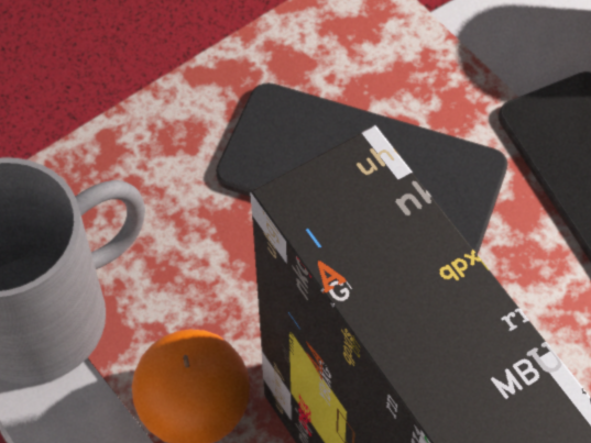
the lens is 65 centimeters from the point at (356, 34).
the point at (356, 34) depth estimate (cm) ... 65
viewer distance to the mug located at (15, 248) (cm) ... 58.1
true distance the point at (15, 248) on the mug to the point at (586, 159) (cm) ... 24.4
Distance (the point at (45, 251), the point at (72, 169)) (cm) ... 4.6
